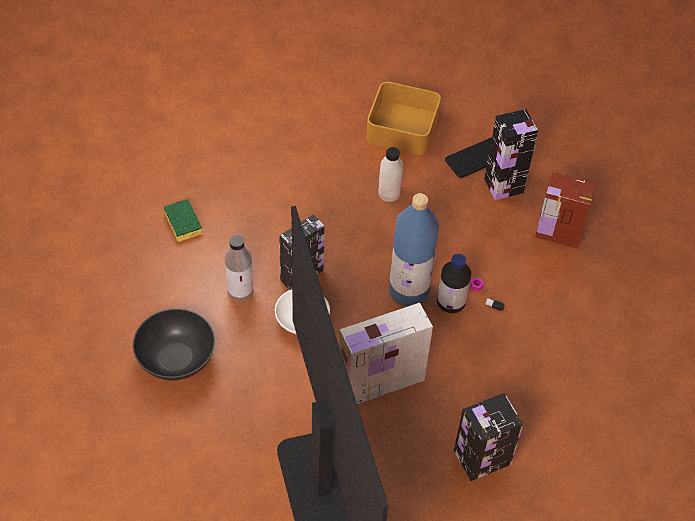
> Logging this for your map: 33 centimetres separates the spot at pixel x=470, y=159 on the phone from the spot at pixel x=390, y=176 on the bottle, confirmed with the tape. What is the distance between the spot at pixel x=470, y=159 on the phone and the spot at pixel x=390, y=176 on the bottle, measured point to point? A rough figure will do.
33 centimetres
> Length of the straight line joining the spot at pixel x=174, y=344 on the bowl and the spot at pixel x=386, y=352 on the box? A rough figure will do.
about 64 centimetres
